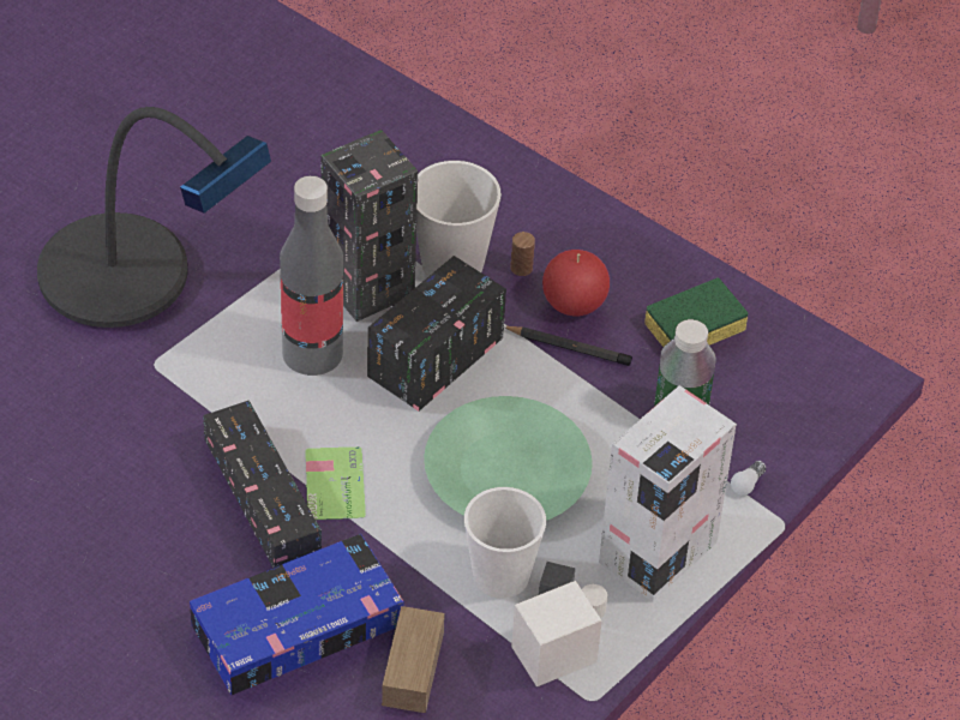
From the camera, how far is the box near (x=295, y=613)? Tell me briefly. It's 255 cm away.
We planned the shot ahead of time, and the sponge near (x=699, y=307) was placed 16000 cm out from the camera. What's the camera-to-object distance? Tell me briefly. That 16000 cm doesn't fit this picture. I'd estimate 283 cm.
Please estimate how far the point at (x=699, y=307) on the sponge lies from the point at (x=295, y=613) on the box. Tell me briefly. ~55 cm
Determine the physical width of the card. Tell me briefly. My estimate is 5 cm.
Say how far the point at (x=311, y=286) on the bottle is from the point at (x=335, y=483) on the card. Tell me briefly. roughly 19 cm
